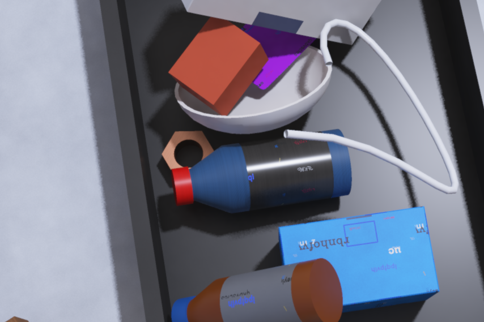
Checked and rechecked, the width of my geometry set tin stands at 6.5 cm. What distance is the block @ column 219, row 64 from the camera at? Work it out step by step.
Actual size ≈ 6.0 cm
Edges: (191, 42), (248, 85)
Size in the image = √((248 − 191)² + (85 − 42)²) = 71 px
Focal length ≈ 1020 px
Depth = focal length × actual size ÷ size in the image = 1020 × 6.0 ÷ 71 = 86.2 cm
